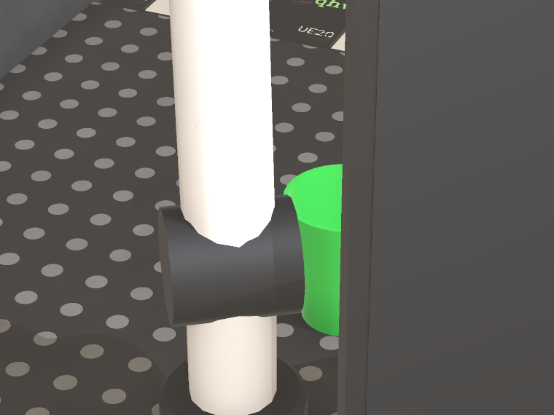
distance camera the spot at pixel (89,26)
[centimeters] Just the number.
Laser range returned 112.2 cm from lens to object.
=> 112.2
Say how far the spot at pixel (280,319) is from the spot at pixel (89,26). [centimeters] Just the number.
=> 34.4
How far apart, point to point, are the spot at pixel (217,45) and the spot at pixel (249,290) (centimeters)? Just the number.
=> 10.6
